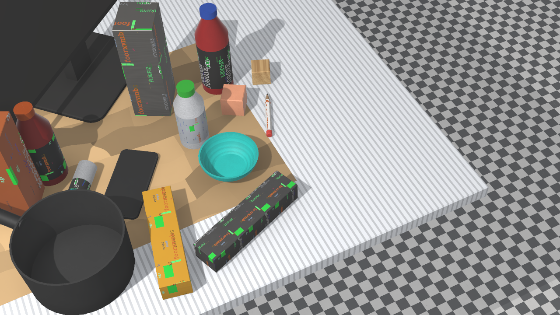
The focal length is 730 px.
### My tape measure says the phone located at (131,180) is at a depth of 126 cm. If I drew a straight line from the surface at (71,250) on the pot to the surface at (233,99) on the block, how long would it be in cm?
About 39 cm

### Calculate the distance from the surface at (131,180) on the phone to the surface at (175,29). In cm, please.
About 40 cm

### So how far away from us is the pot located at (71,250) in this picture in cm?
About 118 cm

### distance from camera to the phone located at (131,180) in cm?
126 cm

